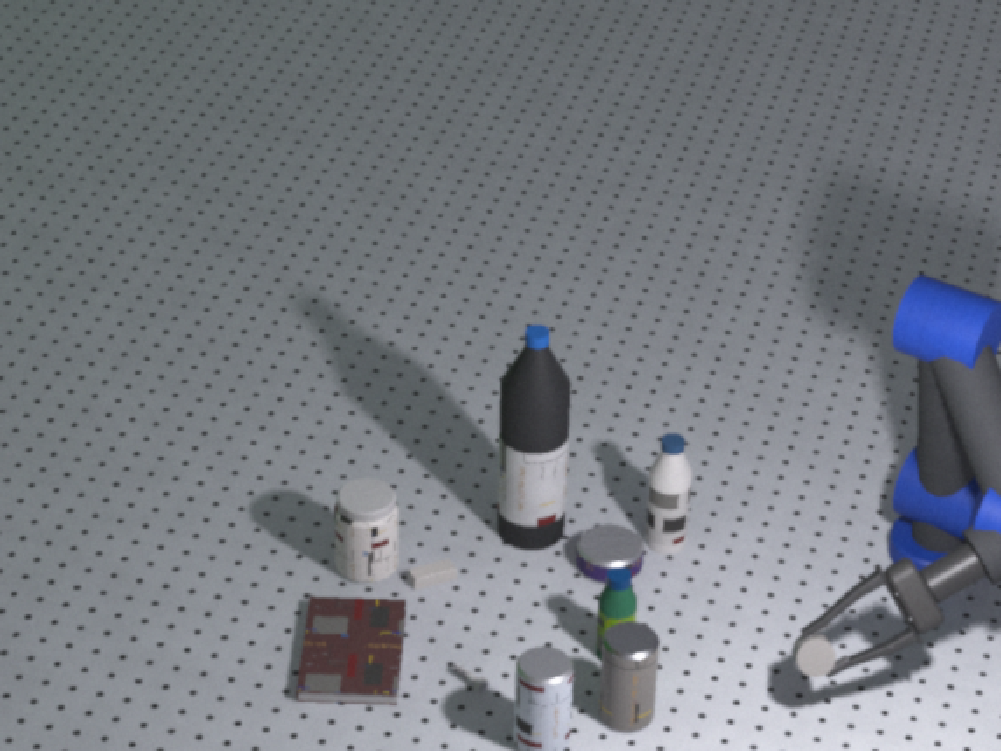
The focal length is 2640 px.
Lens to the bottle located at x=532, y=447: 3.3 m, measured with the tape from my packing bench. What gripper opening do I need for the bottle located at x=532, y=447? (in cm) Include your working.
Distance from the camera = 330.0 cm (as stated)
Edges: (498, 436), (567, 439)
Apparent size = sqrt((567 - 498)^2 + (439 - 436)^2) = 69 px
Real size = distance from the camera * apparent size / focal length = 330.0 * 69 / 2640 = 8.6 cm
